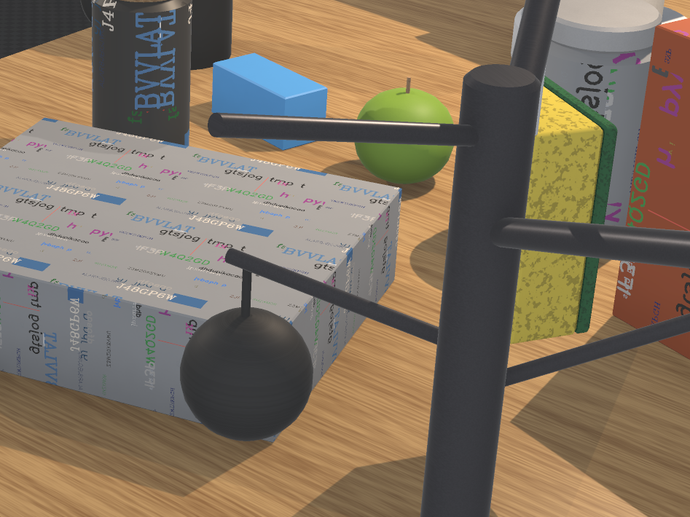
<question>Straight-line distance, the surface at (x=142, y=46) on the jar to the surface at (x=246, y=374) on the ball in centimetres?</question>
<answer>43 cm</answer>
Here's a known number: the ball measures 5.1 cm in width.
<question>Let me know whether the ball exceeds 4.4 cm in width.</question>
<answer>yes</answer>
